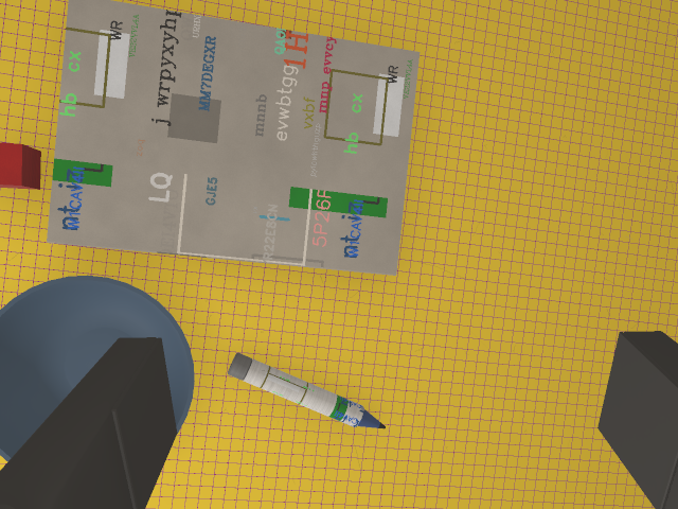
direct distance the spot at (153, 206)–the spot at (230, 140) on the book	7 centimetres
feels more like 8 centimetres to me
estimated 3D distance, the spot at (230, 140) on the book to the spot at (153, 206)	7 centimetres
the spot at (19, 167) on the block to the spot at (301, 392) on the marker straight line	24 centimetres
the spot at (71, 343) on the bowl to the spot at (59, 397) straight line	4 centimetres
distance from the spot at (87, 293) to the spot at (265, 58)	20 centimetres
